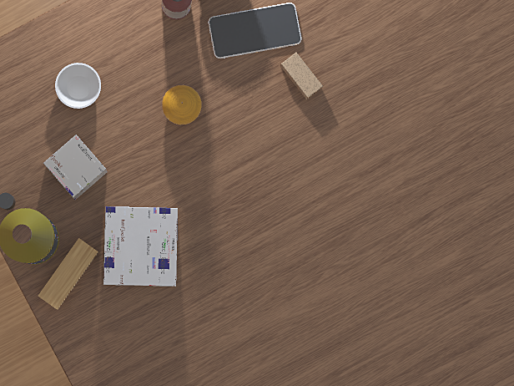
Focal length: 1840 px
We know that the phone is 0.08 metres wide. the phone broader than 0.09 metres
No.

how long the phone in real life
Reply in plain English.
0.16 metres end to end.

